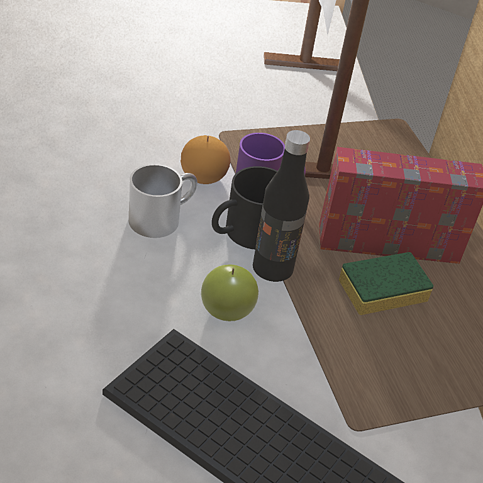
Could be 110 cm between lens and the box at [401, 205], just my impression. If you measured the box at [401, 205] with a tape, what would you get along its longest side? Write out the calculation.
Distance ≈ 123.5 cm
Endpoints: (325, 197), (478, 215)
Size in pixels = √((478 - 325)² + (215 - 197)²) = 154 px
Focal length ≈ 850 px
True size = distance · size in pixels / focal length = 123.5 · 154 / 850 = 22.4 cm
